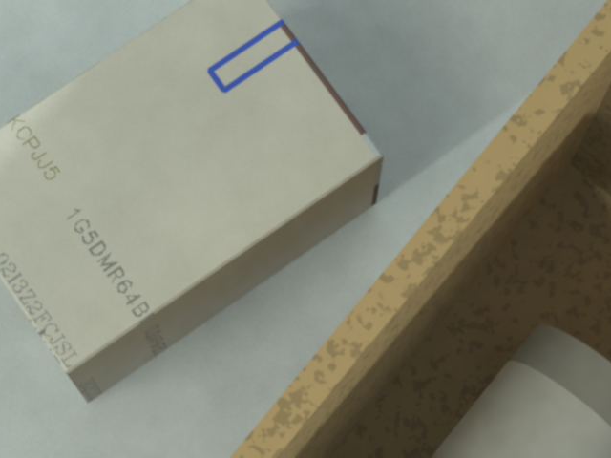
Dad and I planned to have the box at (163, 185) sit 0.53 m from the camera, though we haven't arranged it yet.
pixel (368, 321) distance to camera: 0.499 m
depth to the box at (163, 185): 0.617 m
